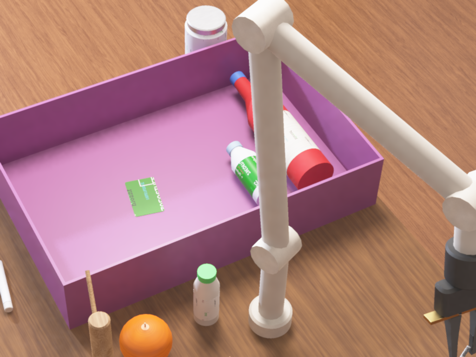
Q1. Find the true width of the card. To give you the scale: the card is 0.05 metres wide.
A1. 0.05 metres.

